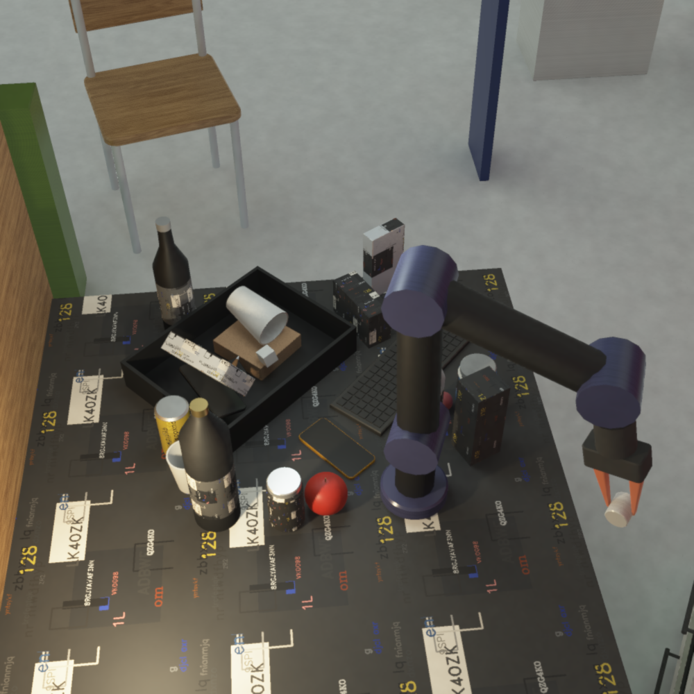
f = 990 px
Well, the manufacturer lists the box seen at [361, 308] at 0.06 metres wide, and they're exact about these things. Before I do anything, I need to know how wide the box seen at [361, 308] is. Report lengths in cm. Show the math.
Physical size ≈ 6.0 cm (from the question)
No estimate is needed, so the answer is 6.0 cm.
